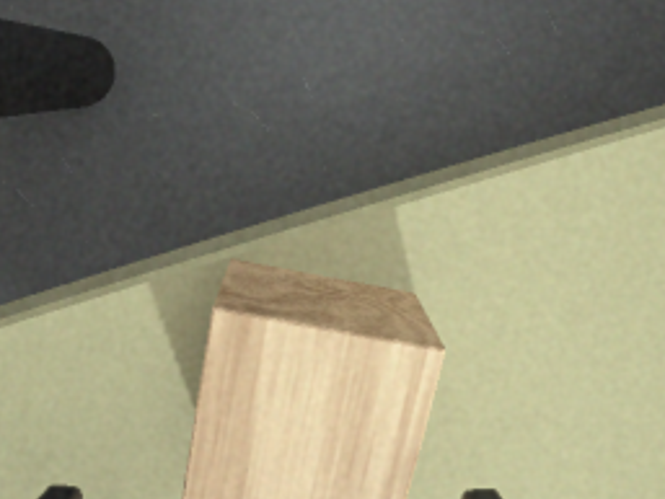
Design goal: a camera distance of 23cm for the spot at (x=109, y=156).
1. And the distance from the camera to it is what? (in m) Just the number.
1.02
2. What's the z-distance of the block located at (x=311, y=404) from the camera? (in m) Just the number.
0.172
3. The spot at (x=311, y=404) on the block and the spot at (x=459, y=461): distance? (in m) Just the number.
0.074
